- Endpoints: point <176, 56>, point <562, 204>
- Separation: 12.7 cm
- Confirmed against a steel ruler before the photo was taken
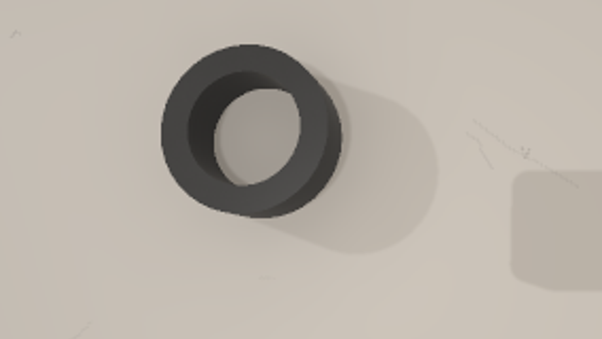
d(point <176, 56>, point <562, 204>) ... 12.7 cm
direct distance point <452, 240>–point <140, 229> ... 9.5 cm
